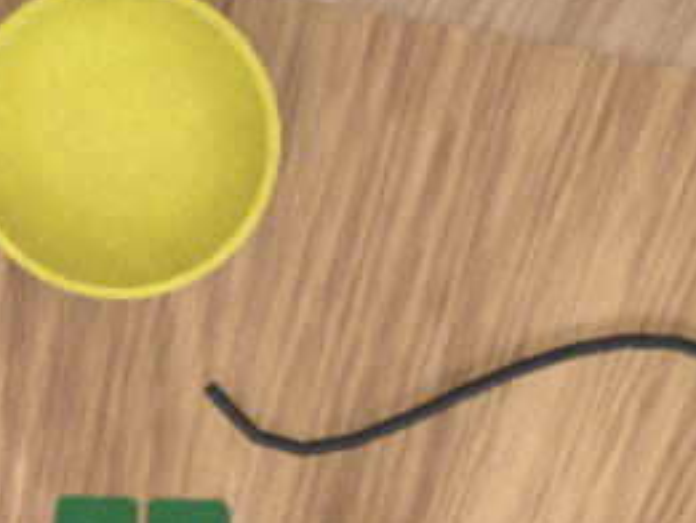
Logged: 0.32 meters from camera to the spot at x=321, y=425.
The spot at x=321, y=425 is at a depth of 0.32 meters.
